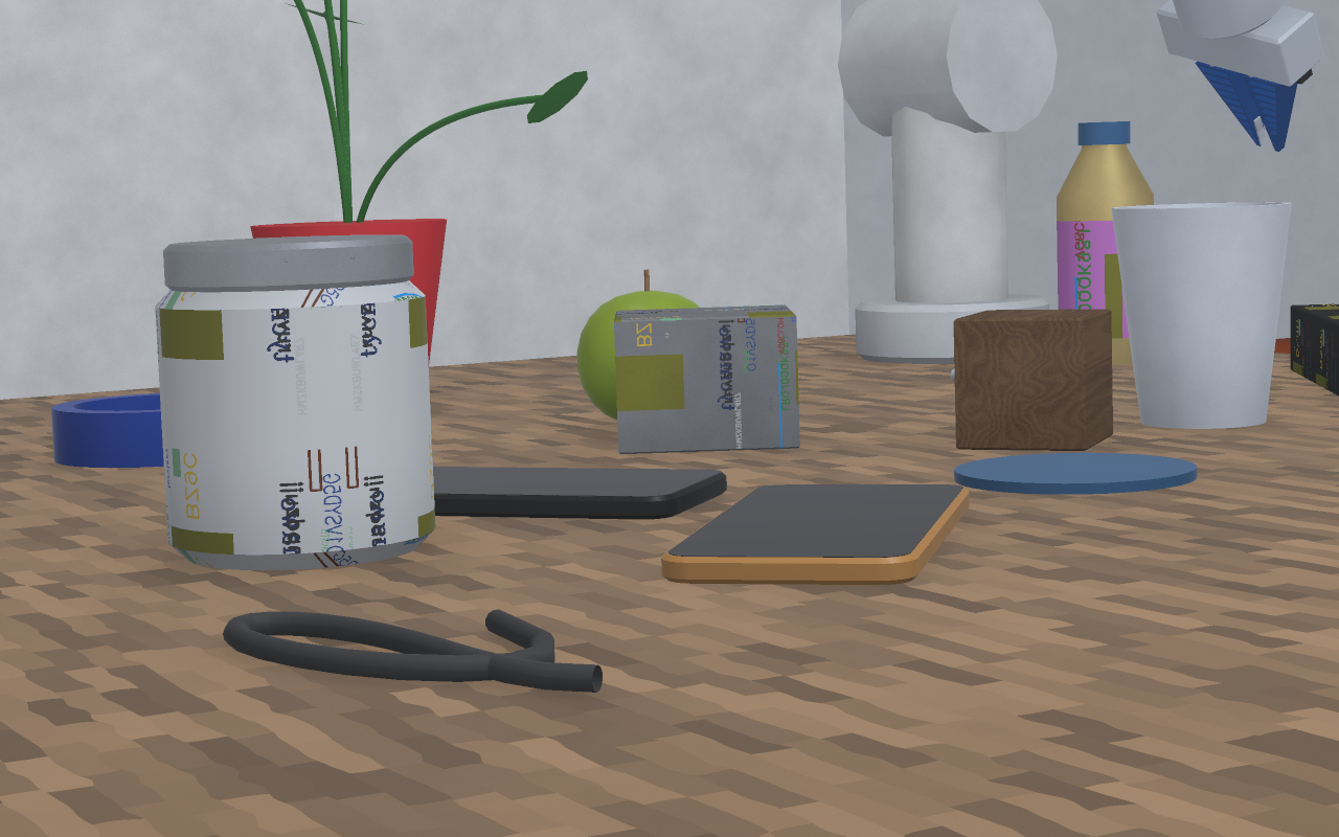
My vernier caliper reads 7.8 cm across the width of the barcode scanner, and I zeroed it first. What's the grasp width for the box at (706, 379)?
7.8 cm.
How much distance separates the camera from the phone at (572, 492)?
87.5 cm.
